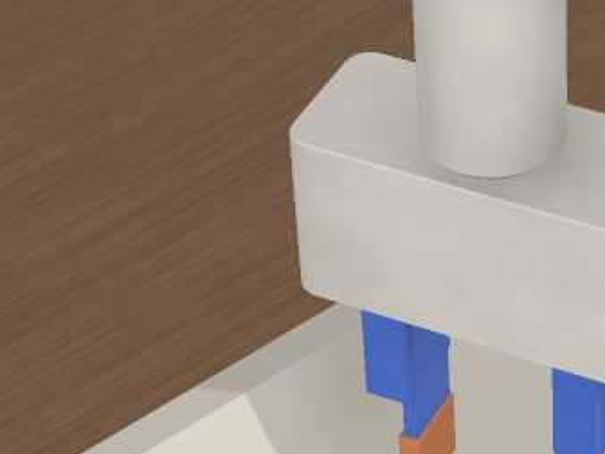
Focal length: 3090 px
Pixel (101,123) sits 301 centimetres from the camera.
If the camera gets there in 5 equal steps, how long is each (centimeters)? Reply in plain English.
Going by the figure you gave, it's 60.2 cm.
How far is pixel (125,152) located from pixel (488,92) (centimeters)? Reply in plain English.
I get 218 cm.
